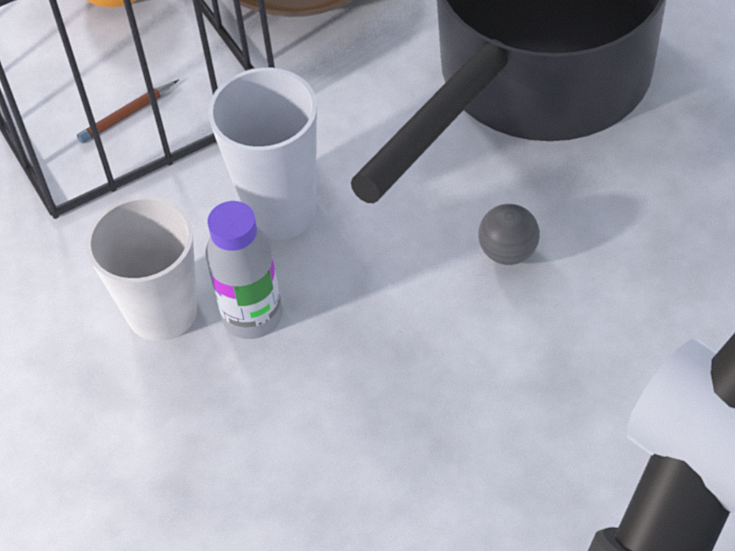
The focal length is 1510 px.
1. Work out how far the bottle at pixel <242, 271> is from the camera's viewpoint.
The bottle at pixel <242, 271> sits about 975 mm away.
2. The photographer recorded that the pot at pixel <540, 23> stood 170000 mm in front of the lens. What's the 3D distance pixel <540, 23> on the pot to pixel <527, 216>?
Approximately 218 mm.
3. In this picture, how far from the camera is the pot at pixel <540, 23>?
About 1184 mm, going by the photo. Is 170000 mm a typo?
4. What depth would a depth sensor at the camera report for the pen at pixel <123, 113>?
Estimated at 1151 mm.
